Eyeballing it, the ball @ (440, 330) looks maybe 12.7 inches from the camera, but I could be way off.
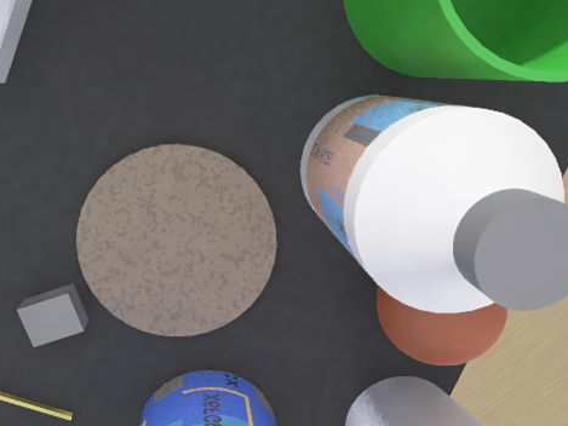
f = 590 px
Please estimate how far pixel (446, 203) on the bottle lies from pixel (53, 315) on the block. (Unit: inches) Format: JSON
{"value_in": 7.6}

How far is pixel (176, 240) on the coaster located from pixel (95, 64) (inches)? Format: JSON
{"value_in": 3.6}

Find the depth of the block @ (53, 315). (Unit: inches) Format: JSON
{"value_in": 10.9}

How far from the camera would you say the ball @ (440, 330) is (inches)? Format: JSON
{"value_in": 10.3}

